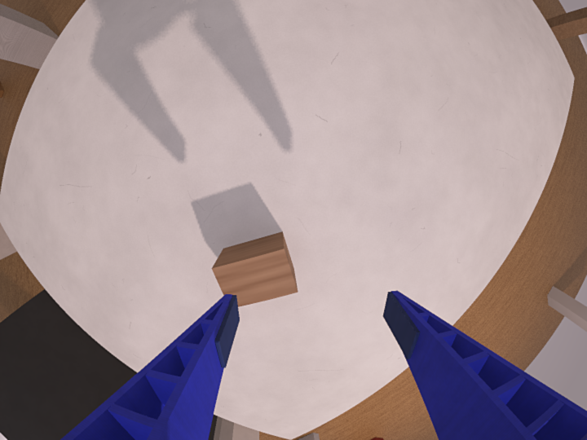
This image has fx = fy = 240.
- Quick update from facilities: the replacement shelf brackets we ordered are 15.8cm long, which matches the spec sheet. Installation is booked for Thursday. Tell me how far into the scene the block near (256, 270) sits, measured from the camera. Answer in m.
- 0.13 metres
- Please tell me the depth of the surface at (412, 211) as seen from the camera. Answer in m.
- 0.164 metres
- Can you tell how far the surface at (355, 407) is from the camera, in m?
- 1.355 metres
